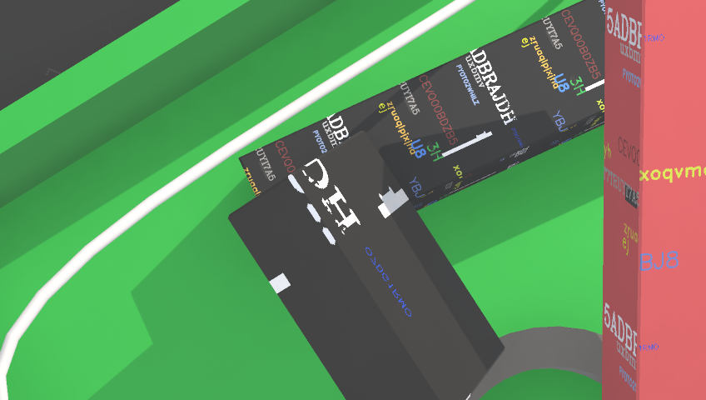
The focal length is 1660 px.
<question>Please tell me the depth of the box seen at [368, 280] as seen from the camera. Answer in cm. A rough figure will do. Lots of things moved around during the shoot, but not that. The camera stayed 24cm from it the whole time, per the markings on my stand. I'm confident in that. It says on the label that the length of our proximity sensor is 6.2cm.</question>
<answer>24cm</answer>
